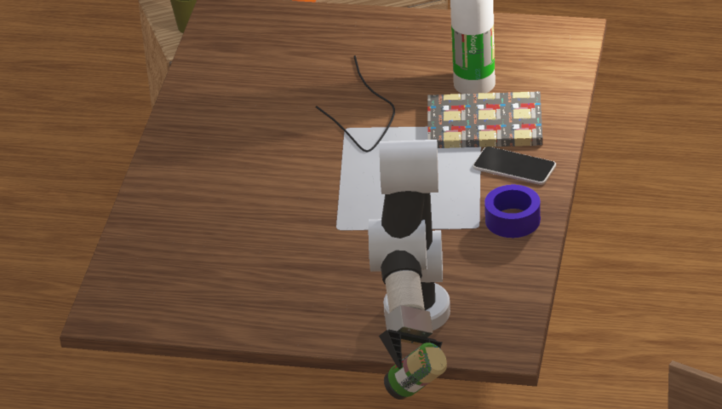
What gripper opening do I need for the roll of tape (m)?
0.11
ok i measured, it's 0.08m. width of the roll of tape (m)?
0.08
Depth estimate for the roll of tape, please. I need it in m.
3.94
